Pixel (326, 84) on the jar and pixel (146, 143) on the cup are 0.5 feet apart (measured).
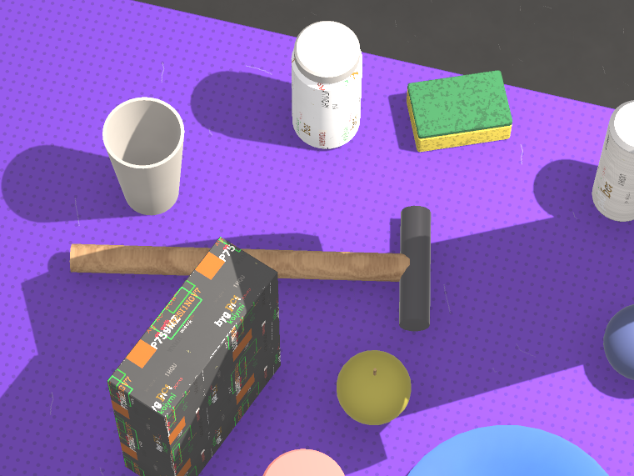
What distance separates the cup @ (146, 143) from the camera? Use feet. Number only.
5.6

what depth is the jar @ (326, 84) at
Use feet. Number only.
5.4

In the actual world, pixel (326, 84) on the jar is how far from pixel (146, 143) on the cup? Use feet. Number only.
0.5

